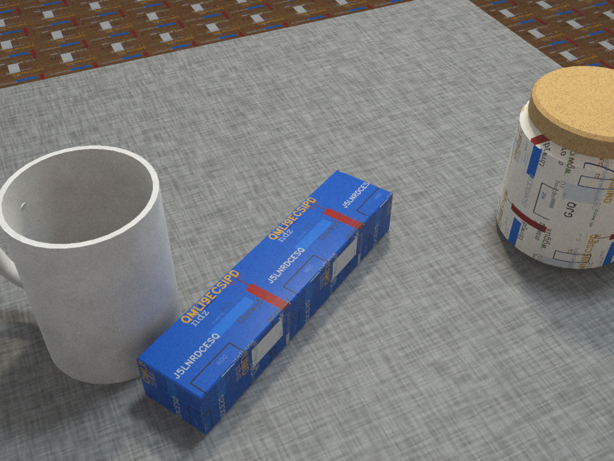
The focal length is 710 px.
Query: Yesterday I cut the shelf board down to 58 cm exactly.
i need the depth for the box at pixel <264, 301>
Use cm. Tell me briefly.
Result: The depth of the box at pixel <264, 301> is 39.8 cm.
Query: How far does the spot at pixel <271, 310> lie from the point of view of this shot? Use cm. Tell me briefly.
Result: The distance from the camera to the spot at pixel <271, 310> is 39.3 cm.
